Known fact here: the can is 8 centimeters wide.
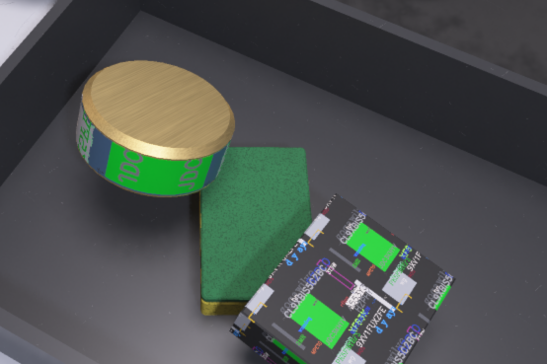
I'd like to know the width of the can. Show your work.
Real span ≈ 8.0 cm (given)
No estimate is needed, so the answer is 8.0 cm.
